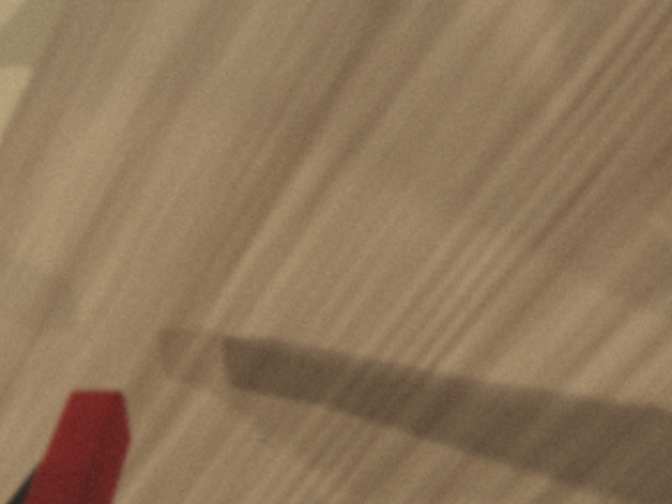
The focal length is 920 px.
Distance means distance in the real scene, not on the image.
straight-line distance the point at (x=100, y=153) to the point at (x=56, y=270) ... 2 centimeters
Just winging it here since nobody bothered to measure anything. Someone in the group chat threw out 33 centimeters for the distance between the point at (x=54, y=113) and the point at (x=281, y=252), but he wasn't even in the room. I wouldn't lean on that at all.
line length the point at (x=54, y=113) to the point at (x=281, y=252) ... 4 centimeters
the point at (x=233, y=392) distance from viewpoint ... 15 centimeters
